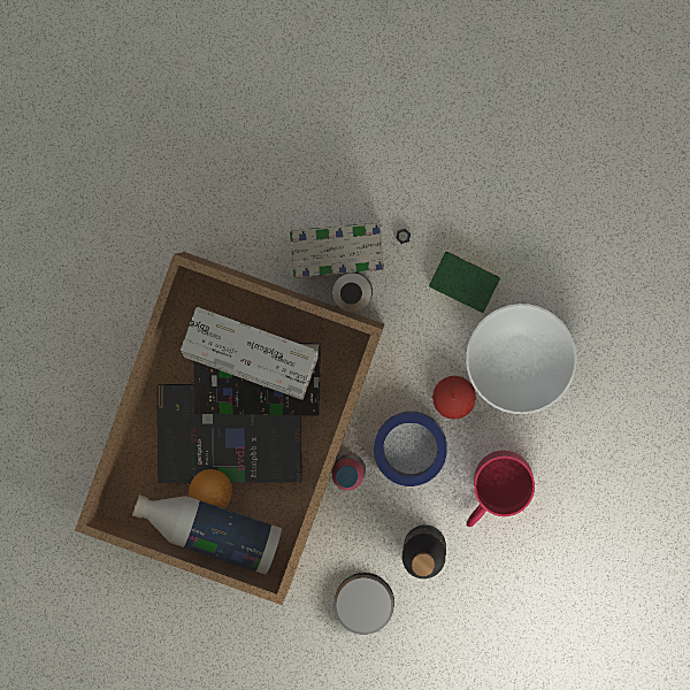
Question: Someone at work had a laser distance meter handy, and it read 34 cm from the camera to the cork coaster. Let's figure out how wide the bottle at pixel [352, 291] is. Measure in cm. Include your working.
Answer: Depth ≈ 427.3 cm
Opposite edges: (332, 292), (372, 292)
Apparent size = 372 − 332 = 40 px
Focal length ≈ 3100 px
True size = depth × apparent size / focal length = 427.3 × 40 / 3100 = 5.5 cm
